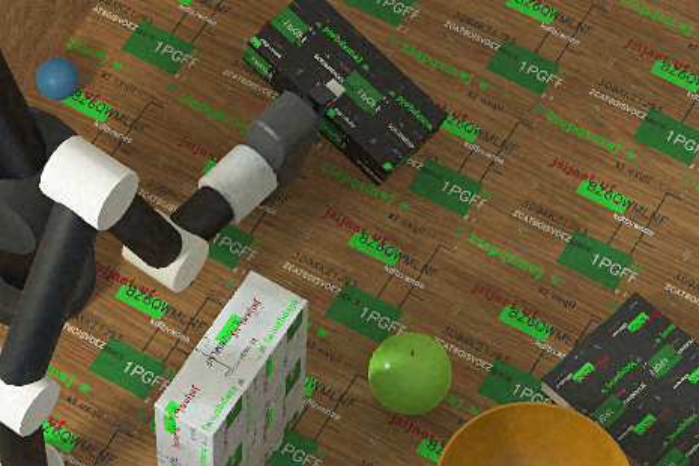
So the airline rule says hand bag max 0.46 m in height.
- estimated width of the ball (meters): 0.04
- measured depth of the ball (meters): 2.71
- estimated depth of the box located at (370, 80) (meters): 2.63
